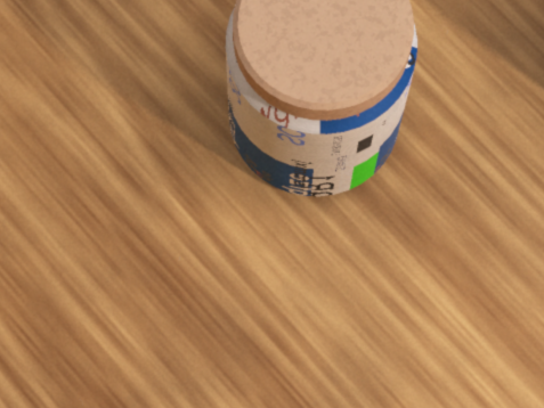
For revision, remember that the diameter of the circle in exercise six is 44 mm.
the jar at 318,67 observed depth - 592 mm.
